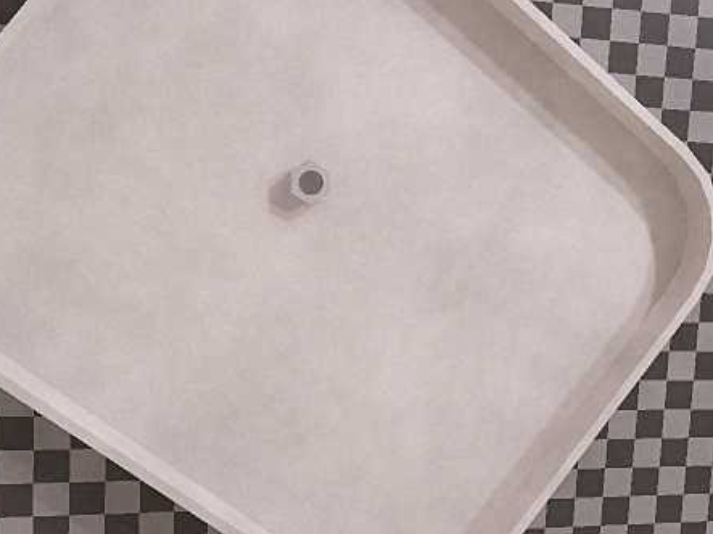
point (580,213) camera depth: 40 cm
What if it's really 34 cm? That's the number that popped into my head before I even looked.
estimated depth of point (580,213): 40 cm
